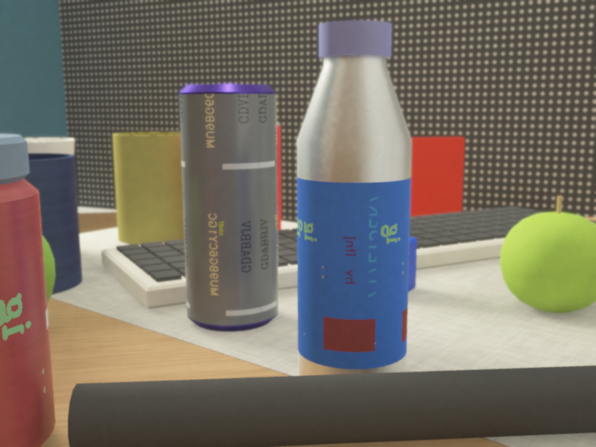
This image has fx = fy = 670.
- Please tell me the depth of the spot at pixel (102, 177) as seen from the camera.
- around 4.926m
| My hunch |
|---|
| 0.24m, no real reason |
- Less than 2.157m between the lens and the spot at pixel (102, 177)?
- no
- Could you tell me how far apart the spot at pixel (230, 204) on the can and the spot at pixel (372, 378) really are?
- around 0.144m
